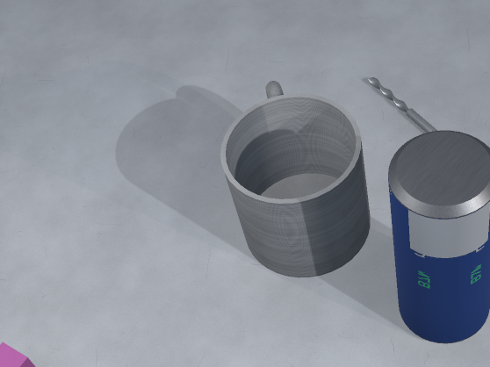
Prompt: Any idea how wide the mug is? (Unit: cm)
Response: 7.9 cm.

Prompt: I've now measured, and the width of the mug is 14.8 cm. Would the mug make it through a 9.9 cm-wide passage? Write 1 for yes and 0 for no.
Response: 0

